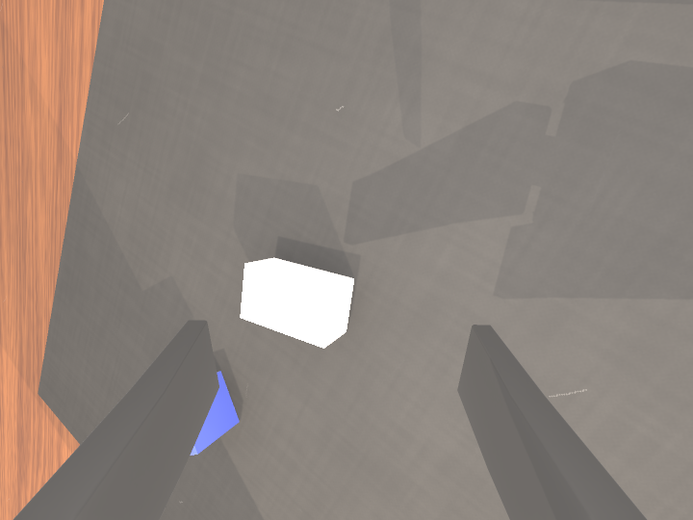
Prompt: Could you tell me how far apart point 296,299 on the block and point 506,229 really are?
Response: 8 cm.

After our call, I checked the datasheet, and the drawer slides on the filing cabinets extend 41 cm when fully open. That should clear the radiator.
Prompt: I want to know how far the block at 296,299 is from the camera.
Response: 14 cm.

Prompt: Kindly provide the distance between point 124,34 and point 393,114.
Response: 17 cm.

